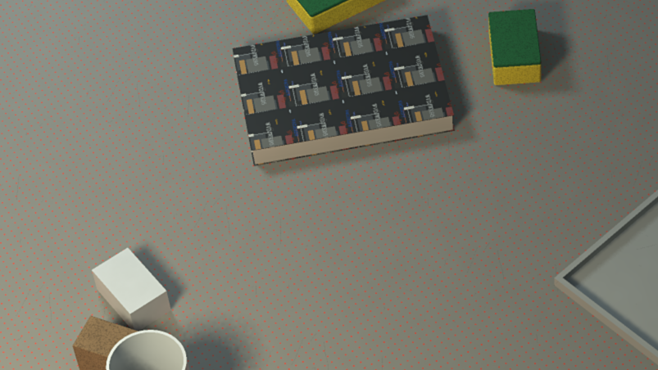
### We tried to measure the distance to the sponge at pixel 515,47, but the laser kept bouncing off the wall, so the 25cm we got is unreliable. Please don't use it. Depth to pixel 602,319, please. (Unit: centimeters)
247 cm

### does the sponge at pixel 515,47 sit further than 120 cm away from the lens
yep

